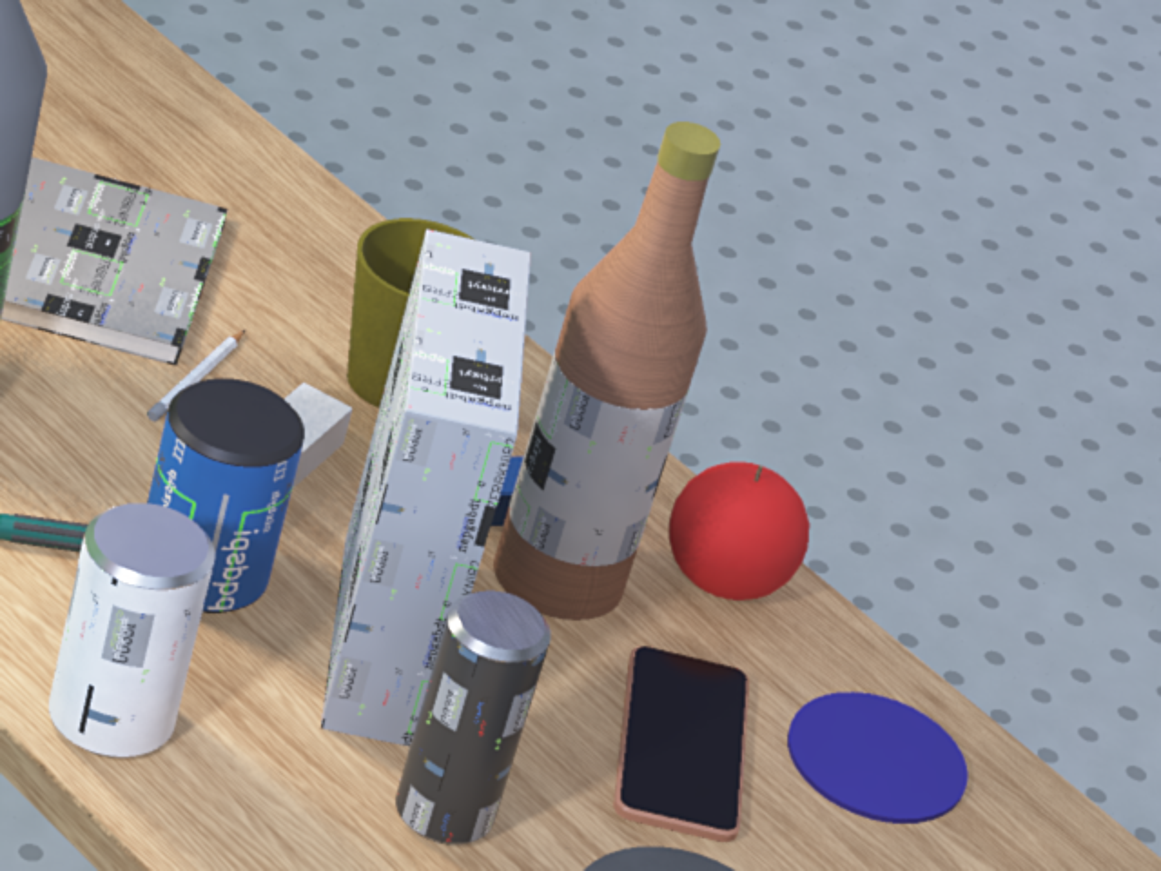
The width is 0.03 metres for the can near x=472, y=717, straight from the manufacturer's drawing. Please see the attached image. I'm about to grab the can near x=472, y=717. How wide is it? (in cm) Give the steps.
True size ≈ 3.0 cm, as given
Answer: 3.0 cm
